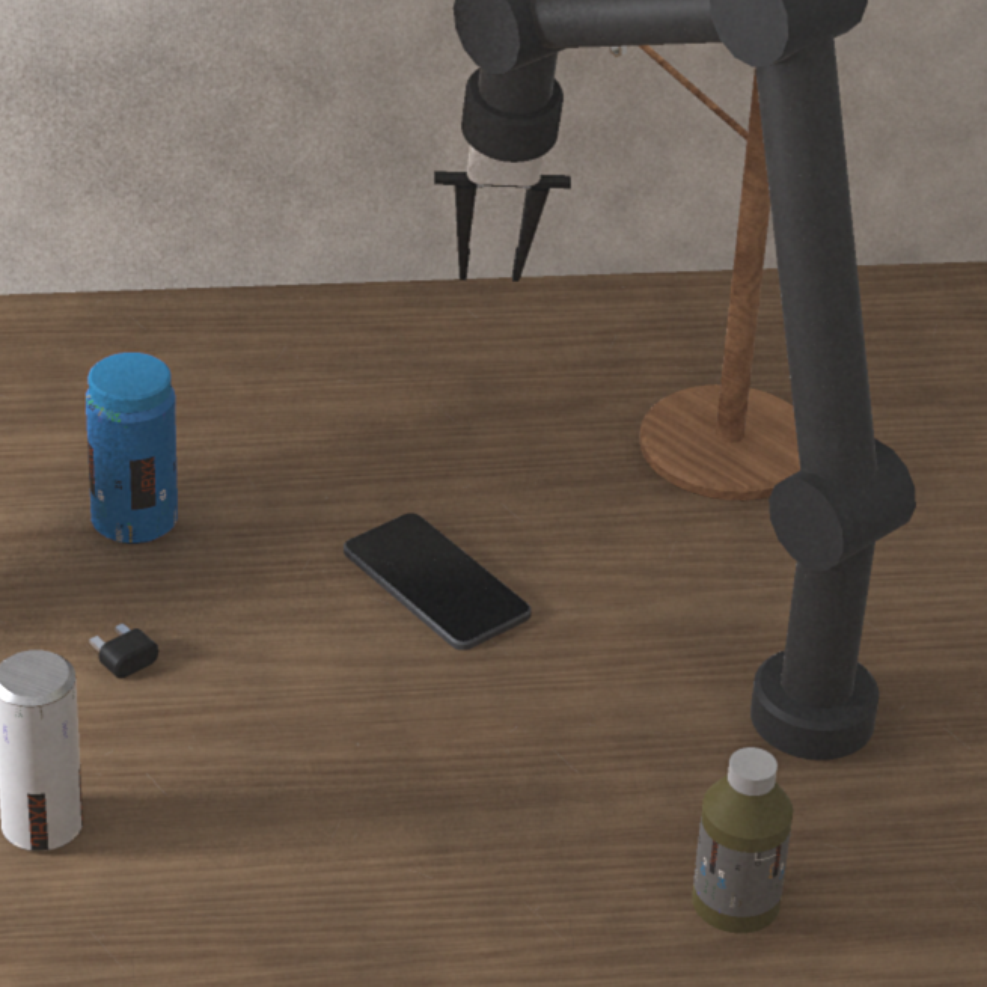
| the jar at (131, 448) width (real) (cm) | 6 |
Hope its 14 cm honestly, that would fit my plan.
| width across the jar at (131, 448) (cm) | 6 |
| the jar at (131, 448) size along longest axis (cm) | 14 |
